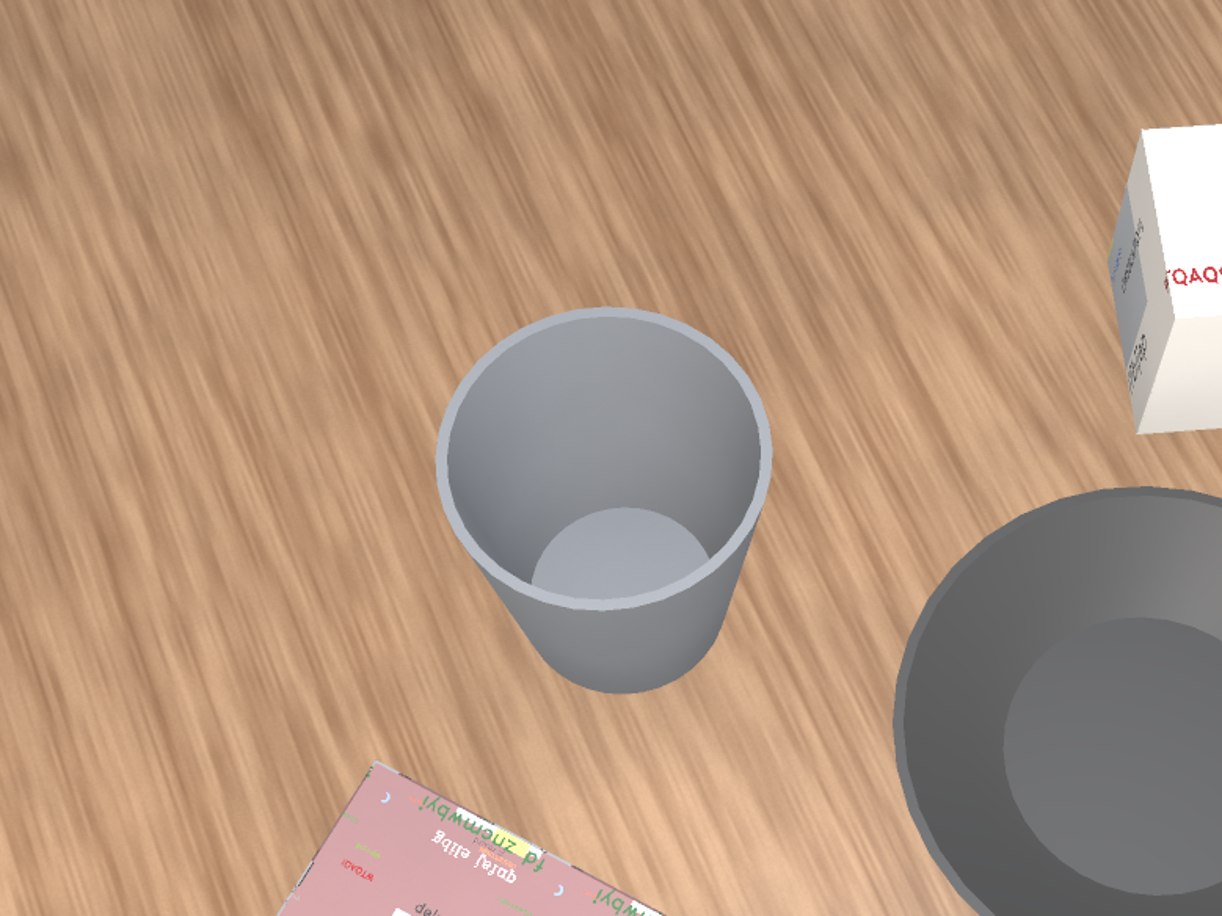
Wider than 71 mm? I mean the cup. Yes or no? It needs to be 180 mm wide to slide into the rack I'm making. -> yes
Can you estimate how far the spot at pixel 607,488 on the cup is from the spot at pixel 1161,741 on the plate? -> about 177 mm
